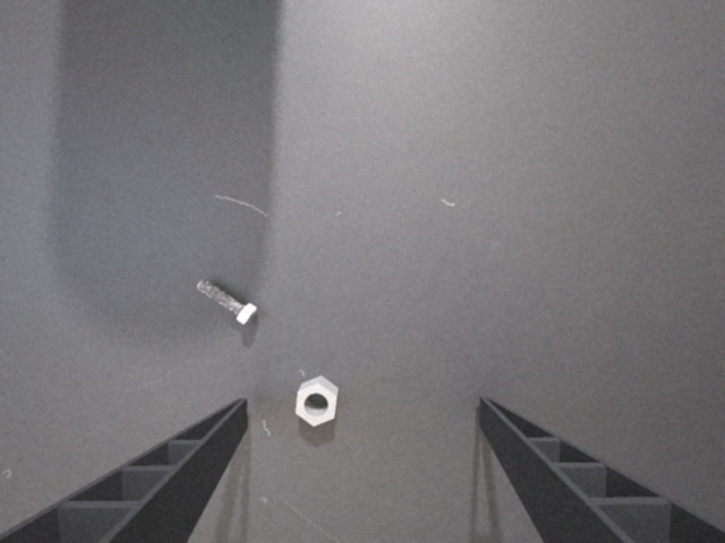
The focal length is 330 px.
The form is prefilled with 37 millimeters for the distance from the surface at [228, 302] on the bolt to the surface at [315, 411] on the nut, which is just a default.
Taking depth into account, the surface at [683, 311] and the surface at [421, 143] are 106 millimeters apart.
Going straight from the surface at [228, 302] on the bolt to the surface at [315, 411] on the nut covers 47 millimeters.
